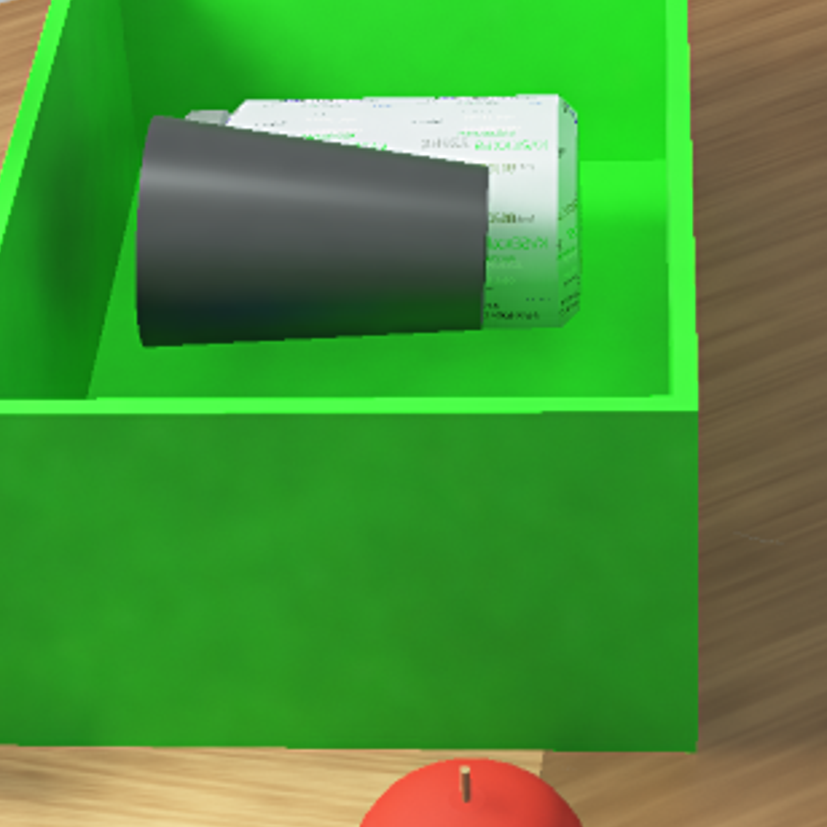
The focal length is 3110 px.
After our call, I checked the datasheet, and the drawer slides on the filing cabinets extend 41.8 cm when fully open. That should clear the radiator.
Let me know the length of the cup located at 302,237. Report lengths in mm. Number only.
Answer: 102
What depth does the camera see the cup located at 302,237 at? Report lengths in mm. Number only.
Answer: 919
